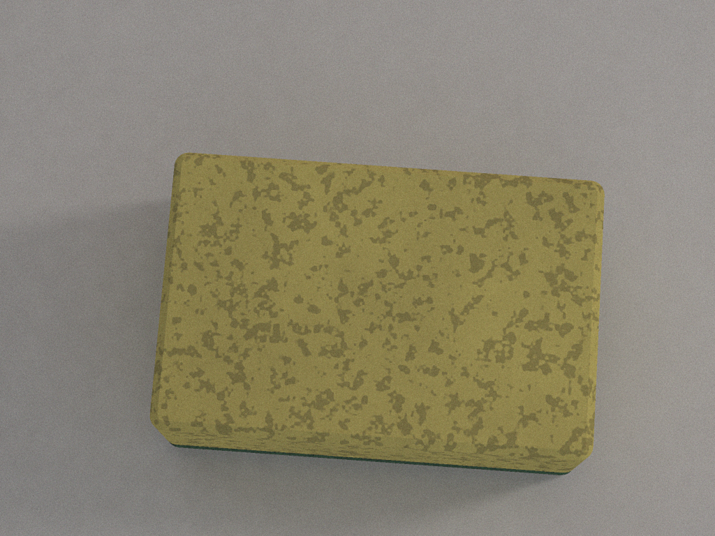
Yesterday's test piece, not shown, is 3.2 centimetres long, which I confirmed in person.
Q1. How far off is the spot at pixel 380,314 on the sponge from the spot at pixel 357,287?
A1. About 0.8 centimetres, straight-line.

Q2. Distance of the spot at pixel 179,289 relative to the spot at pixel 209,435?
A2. I'd say 3.5 centimetres.

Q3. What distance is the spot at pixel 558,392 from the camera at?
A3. About 40.5 centimetres.

